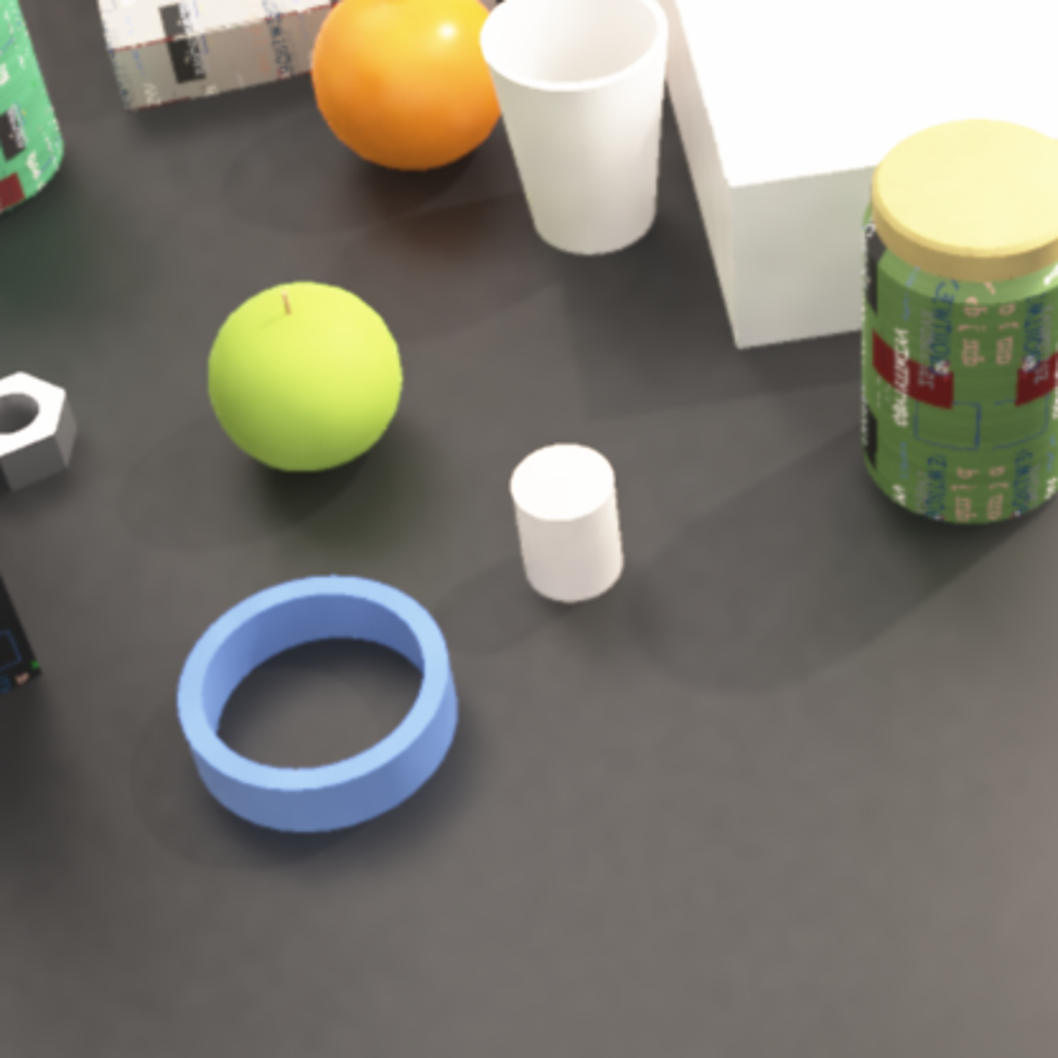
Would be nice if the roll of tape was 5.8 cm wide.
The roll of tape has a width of 8.8 cm.
